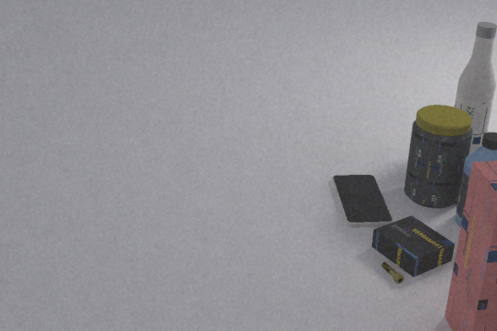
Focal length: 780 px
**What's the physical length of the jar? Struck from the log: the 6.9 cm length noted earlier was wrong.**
~15.1 cm.

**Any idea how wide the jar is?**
~8.1 cm.

